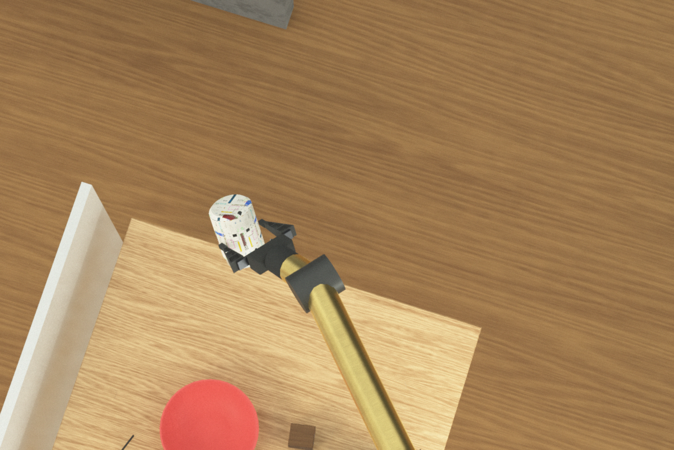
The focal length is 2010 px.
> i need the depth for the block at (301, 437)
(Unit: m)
It's roughly 3.79 metres from the lens.
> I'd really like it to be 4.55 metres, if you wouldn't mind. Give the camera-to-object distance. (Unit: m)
3.79 metres from the camera.
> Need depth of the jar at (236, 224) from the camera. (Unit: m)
I'd say 3.63 metres.
